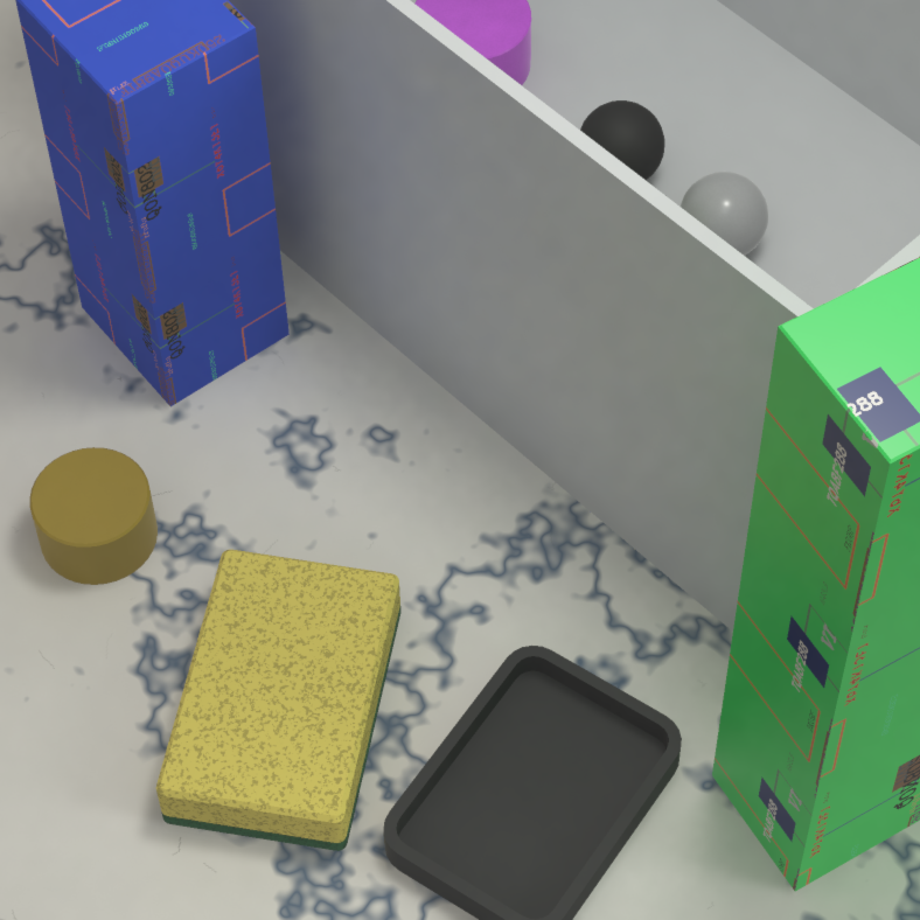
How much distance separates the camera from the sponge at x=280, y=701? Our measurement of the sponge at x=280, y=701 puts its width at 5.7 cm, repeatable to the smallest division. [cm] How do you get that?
Actual span = 5.7 cm, as given
Opposite edges: (187, 677), (375, 720)
Apparent span = √((375 - 187)² + (720 - 677)²) = 193 px
Focal length ≈ 2600 px
Distance from the camera = focal length · actual span / apparent span = 2600 · 5.7 / 193 = 76.8 cm
